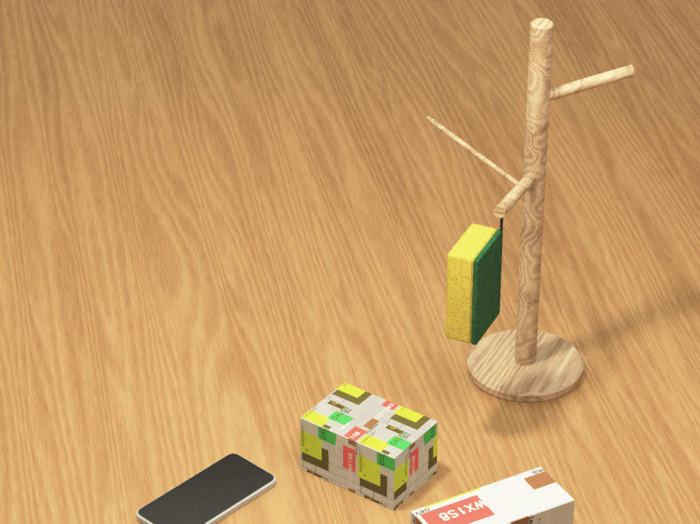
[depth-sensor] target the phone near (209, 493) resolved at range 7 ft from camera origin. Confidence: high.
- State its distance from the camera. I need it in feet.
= 7
